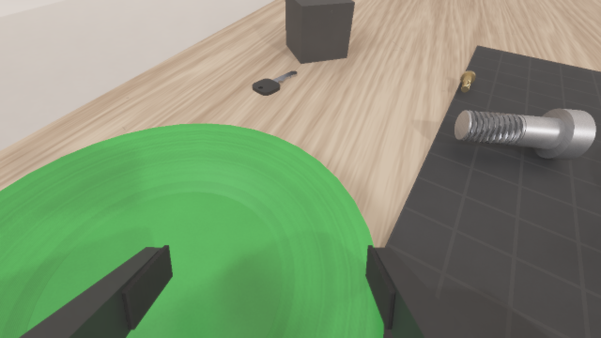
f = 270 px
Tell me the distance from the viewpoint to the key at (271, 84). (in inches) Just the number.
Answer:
9.2
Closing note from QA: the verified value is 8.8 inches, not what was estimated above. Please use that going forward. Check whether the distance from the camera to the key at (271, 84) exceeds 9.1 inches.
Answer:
no
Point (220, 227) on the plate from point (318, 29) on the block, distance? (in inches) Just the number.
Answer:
7.8
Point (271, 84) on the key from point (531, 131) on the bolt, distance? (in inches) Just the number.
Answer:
7
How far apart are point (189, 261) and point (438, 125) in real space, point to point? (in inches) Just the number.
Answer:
7.1
